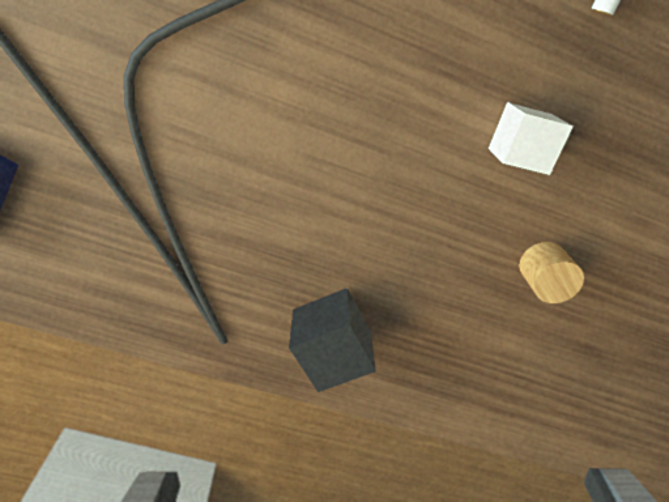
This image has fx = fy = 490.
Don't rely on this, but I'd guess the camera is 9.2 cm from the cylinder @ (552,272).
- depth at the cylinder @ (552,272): 29.2 cm.
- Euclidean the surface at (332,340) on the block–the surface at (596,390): 22.3 cm.
